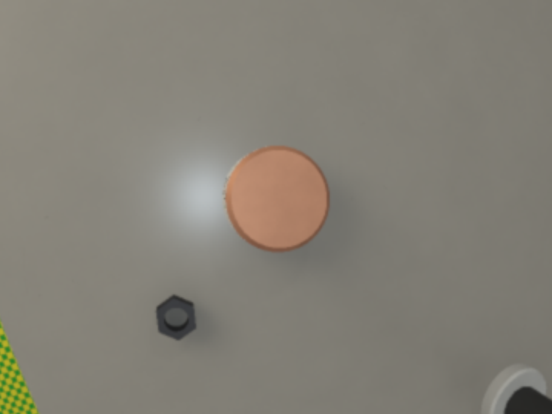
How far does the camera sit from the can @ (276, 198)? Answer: 365 mm
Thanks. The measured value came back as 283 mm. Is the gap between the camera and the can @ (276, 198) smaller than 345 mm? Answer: yes
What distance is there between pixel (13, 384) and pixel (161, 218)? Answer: 842 mm
